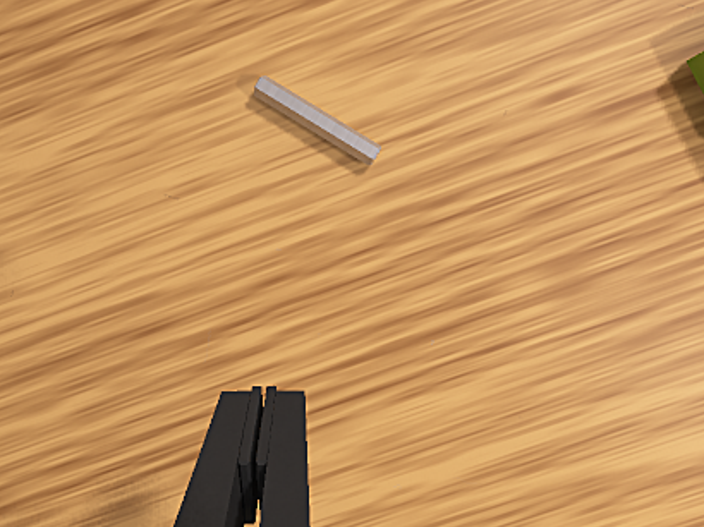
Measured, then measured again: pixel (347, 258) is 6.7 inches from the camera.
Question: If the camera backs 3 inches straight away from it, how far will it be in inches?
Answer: Going by the figure you gave, it's 9.7 inches.

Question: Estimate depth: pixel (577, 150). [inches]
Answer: The depth is 6.7 inches.

